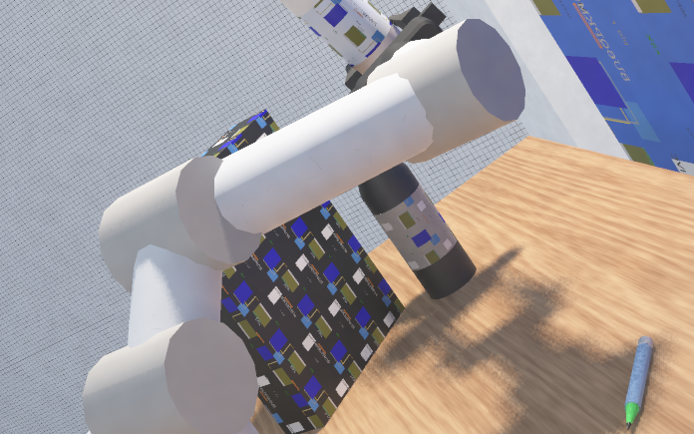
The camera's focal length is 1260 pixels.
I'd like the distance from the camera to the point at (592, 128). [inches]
About 129 in
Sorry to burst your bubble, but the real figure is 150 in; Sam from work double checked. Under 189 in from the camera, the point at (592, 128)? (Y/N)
Y
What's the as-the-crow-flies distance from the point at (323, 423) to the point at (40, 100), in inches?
About 144 in
